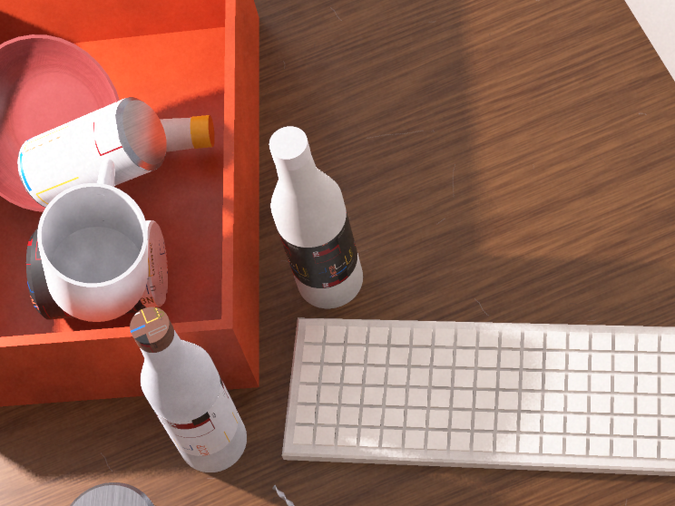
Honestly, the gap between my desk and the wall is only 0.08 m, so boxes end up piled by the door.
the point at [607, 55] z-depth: 1.53 m
